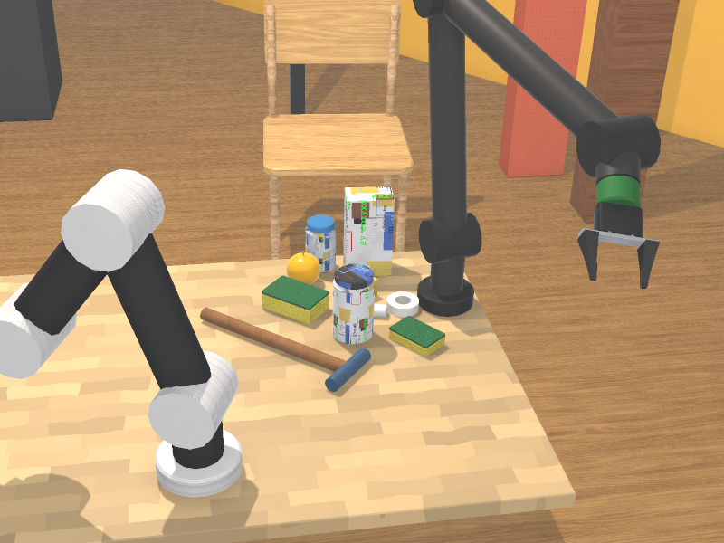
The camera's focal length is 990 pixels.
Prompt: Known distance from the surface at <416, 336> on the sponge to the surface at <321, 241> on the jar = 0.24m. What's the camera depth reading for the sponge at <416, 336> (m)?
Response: Approximately 1.37m.

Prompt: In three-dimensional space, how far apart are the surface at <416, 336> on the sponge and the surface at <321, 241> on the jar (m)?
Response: 0.24m.

